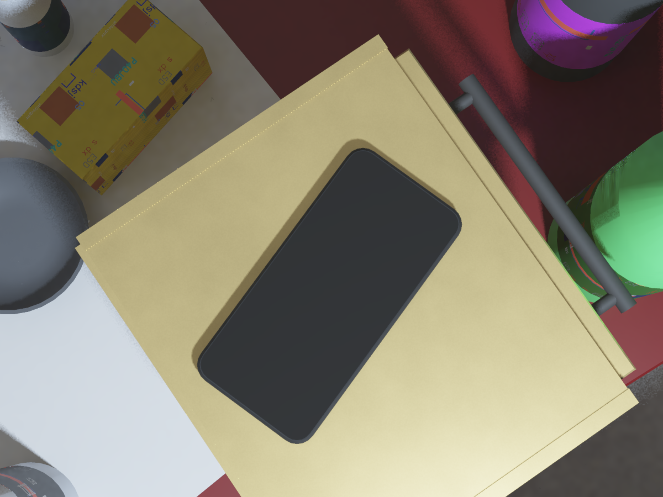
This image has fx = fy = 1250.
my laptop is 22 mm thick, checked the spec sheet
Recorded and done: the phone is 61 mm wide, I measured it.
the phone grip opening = 61 mm.
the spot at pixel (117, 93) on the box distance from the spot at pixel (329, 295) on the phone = 268 mm.
